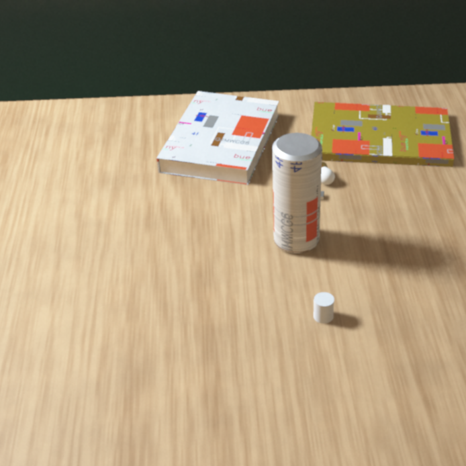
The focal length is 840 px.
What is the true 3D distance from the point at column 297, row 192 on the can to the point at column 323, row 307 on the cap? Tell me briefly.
My estimate is 131 millimeters.
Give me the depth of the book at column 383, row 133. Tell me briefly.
Estimated at 1139 millimeters.
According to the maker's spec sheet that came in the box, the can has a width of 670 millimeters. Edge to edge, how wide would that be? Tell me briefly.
About 51 millimeters, going by the photo. Is 670 millimeters a typo?
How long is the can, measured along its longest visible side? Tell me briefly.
It measures roughly 139 millimeters.
